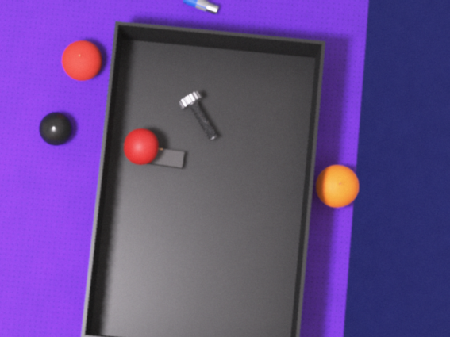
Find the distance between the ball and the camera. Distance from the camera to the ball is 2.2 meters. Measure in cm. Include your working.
Distance = 220.0 cm (as stated)
So the depth is 220.0 cm.
